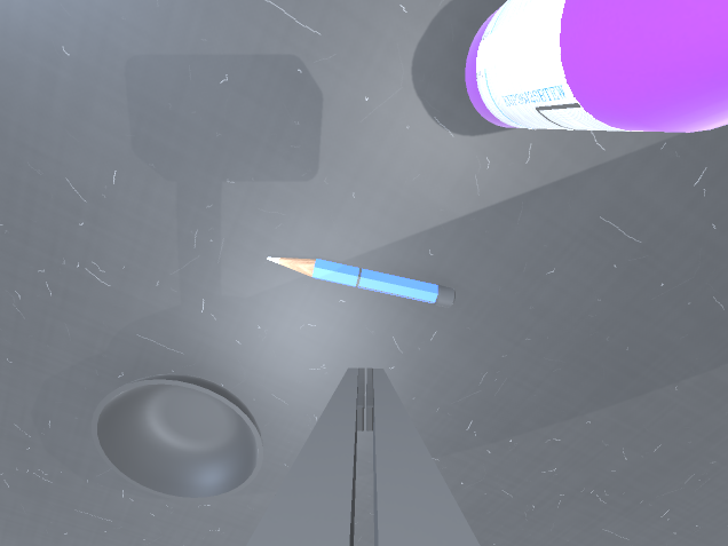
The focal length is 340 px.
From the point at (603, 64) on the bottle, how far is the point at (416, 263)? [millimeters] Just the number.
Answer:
115
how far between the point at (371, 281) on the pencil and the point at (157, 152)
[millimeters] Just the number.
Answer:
111
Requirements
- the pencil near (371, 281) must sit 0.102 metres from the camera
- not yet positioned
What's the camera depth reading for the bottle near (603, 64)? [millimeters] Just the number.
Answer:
62
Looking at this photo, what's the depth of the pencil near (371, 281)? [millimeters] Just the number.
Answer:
164
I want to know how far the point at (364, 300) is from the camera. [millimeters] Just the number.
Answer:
179
